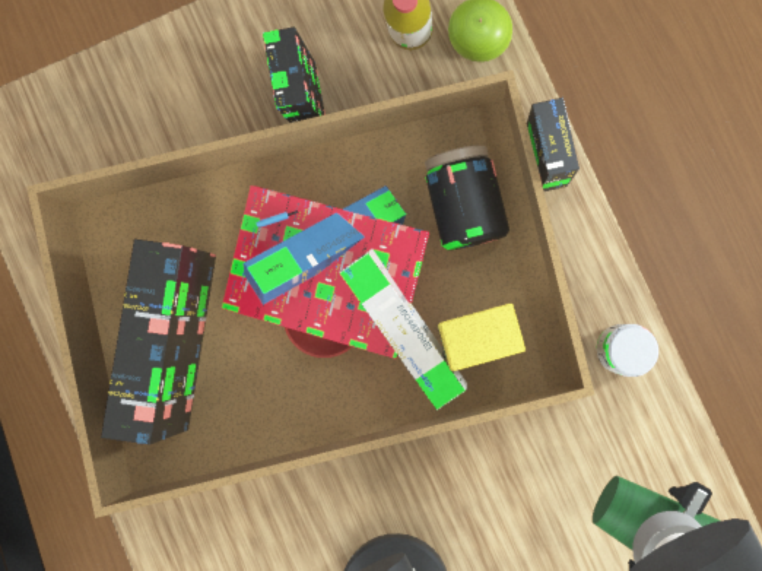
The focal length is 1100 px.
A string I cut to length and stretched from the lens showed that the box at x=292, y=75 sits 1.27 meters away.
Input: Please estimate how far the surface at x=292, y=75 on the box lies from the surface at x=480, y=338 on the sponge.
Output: 0.38 meters
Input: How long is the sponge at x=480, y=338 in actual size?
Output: 0.09 meters.
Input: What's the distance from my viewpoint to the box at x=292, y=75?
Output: The camera is 1.27 meters from the box at x=292, y=75.
